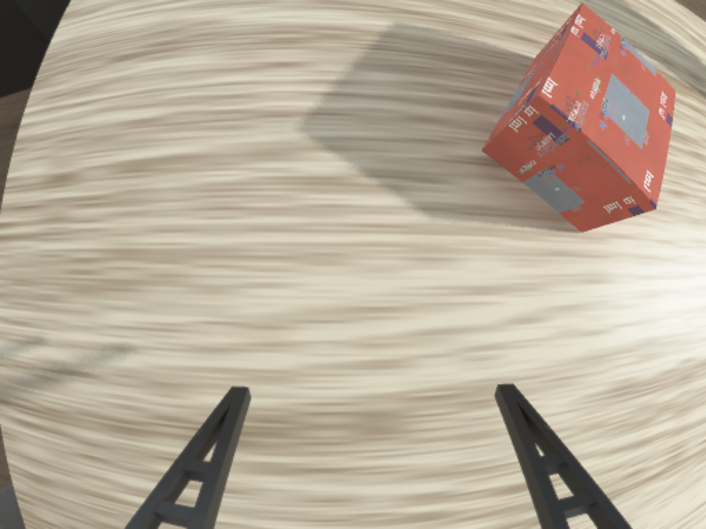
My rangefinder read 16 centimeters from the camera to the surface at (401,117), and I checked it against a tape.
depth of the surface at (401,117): 16 centimeters
